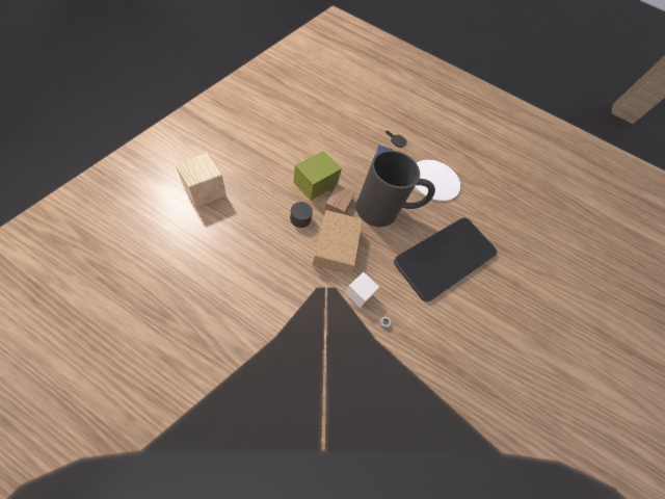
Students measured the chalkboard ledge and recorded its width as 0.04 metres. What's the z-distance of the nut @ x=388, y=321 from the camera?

0.41 metres.

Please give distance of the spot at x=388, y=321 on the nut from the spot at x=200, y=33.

1.98 metres.

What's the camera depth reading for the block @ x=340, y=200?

0.48 metres.

